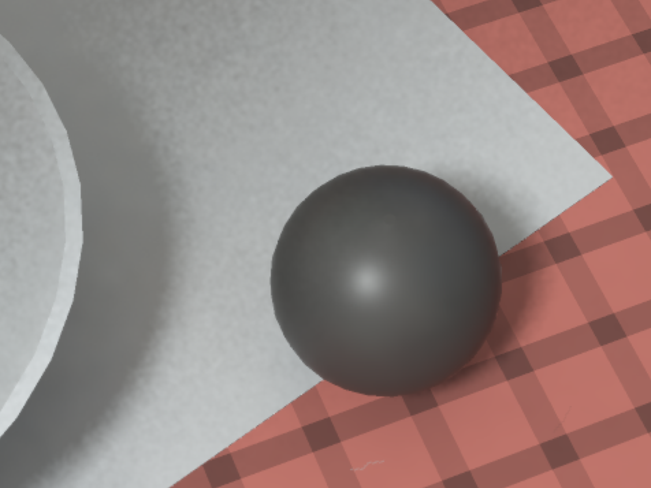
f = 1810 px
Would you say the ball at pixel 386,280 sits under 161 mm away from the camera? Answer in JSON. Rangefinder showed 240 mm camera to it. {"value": false}
